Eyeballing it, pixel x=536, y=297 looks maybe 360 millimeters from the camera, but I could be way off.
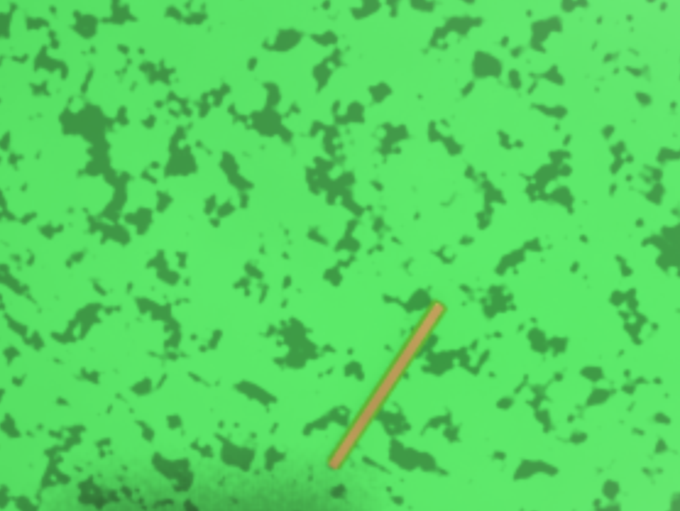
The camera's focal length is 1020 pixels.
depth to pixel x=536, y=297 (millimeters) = 210
